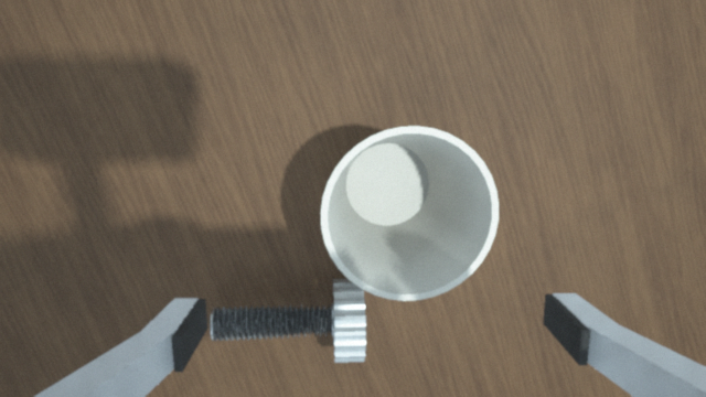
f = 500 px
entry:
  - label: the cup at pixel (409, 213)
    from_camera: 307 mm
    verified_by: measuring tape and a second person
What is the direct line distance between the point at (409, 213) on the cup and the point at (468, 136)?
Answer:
58 mm
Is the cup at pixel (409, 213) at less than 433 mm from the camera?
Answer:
yes
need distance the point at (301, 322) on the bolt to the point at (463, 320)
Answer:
109 mm
